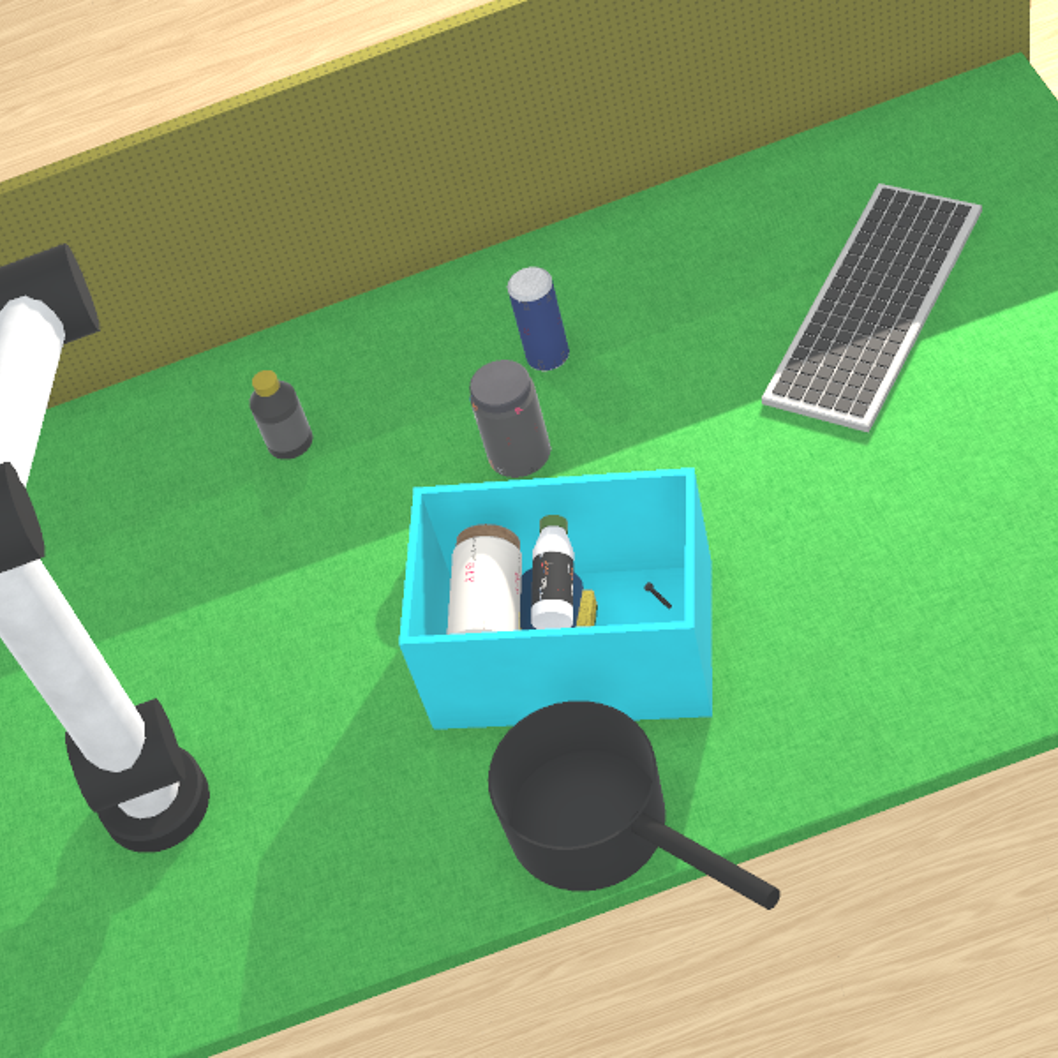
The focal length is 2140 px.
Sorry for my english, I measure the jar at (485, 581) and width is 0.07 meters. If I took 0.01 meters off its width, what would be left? It works out to 0.06 meters.
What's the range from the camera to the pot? 2.14 meters from the camera.
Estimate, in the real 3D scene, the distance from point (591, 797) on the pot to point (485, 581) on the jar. Straight line: 0.24 meters.
